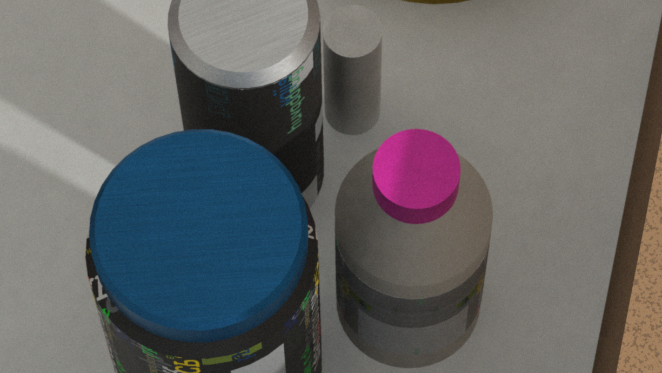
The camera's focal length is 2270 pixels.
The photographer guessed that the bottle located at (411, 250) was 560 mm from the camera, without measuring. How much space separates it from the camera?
787 mm.
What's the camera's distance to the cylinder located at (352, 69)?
860 mm.
